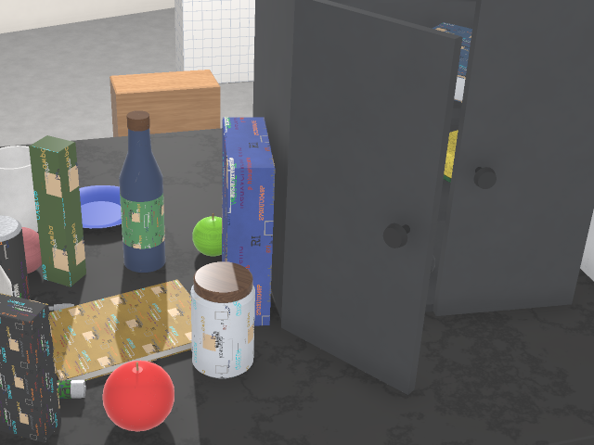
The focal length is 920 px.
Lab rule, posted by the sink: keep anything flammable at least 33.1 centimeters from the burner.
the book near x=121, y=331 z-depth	117.5 centimeters
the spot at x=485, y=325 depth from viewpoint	123.9 centimeters
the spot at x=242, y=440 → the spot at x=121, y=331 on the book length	24.4 centimeters
